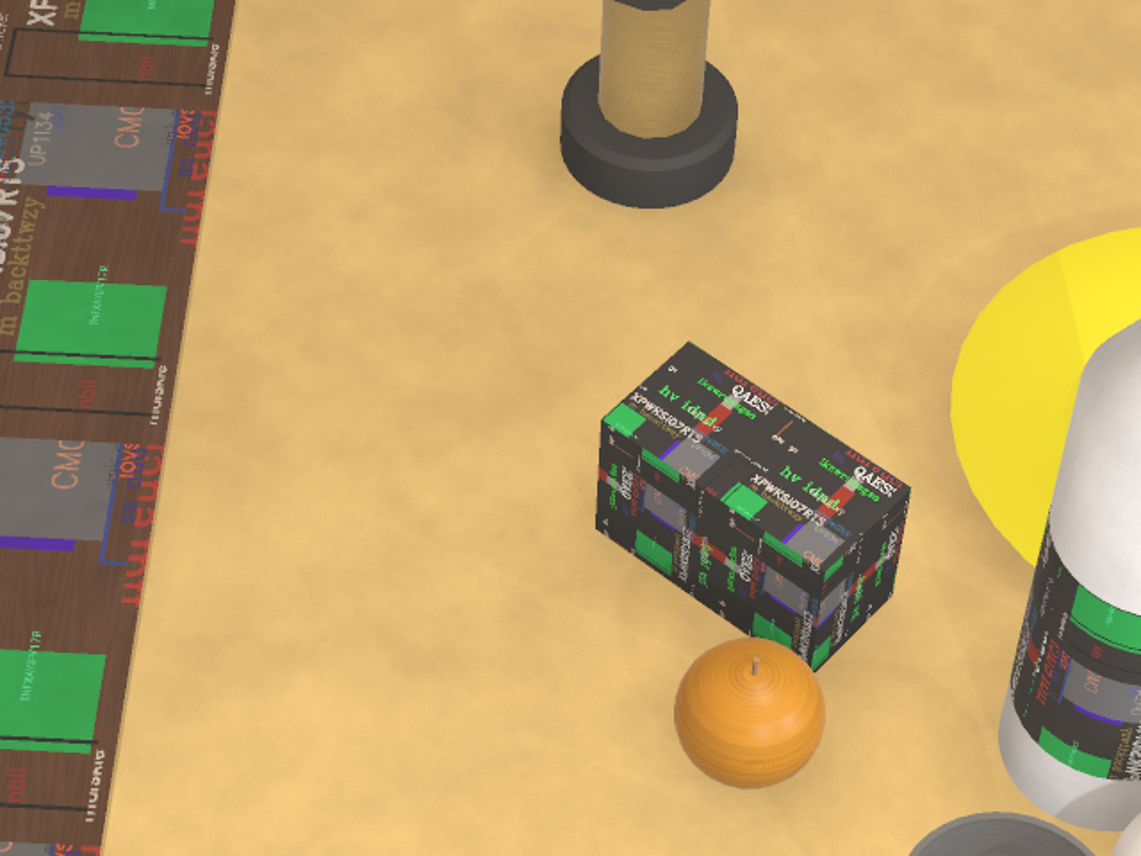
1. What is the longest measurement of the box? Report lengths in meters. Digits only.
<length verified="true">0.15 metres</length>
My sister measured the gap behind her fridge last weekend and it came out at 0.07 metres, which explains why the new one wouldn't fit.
0.15
